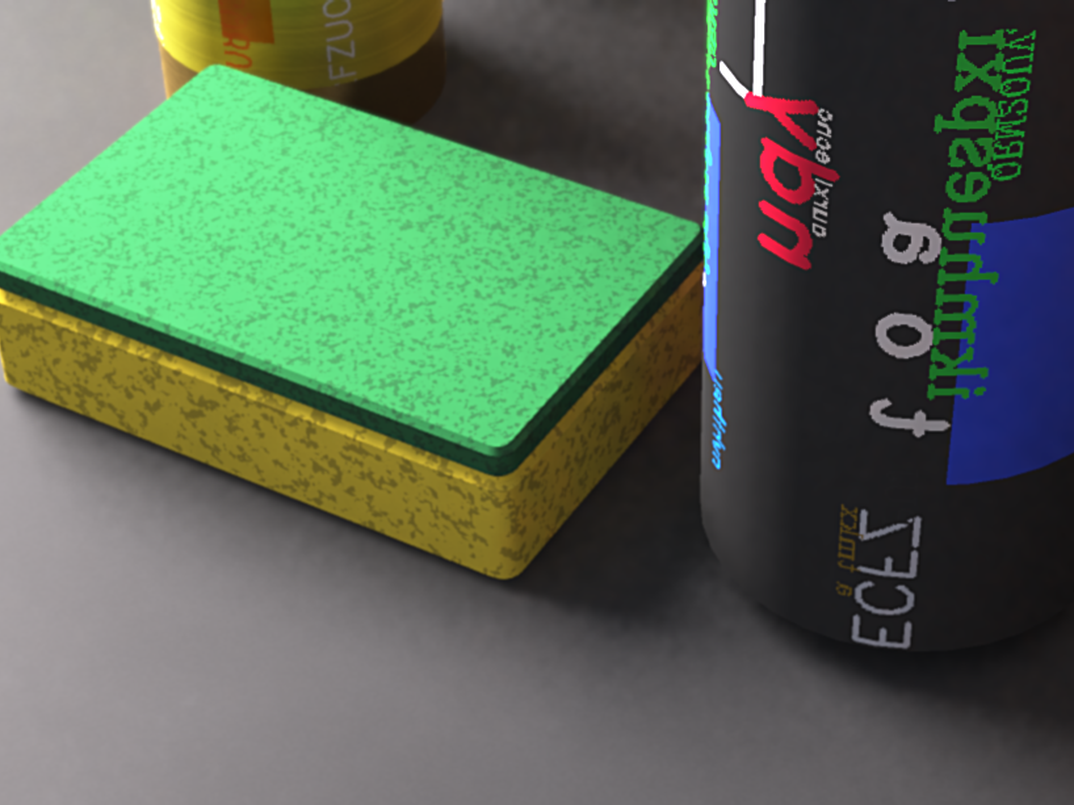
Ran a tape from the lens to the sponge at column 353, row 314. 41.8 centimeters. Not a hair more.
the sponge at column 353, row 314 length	10.4 centimeters
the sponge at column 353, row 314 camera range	41.8 centimeters
